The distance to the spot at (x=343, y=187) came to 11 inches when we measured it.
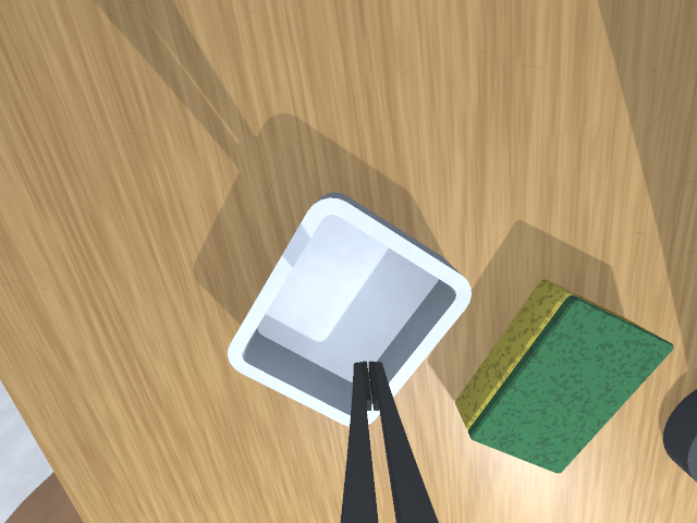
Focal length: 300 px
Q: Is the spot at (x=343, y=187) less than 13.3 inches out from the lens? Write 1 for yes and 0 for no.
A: 1
